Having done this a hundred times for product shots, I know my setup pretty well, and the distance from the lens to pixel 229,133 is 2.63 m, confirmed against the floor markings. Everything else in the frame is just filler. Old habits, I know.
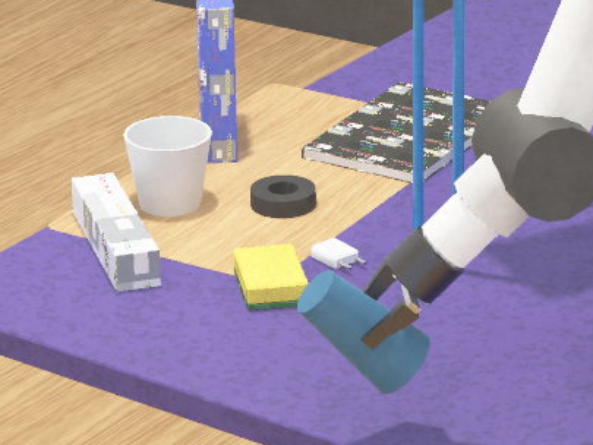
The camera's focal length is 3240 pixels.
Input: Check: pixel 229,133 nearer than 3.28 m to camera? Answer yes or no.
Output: Yes
